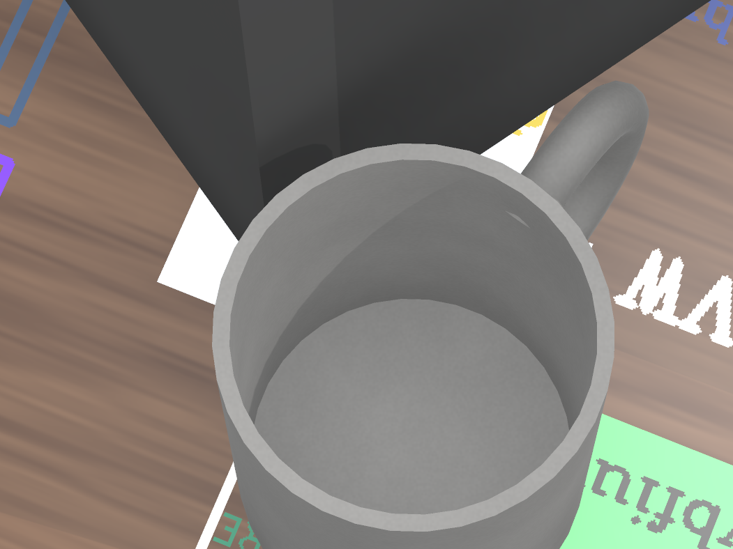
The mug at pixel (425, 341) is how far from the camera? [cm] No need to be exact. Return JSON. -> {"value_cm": 68}
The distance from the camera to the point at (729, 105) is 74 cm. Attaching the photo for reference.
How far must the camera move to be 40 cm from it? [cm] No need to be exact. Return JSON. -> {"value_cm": 34}
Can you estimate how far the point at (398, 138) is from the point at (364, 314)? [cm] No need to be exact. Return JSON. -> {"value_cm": 5}
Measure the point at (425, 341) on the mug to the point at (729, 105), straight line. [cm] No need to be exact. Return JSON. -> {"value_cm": 9}
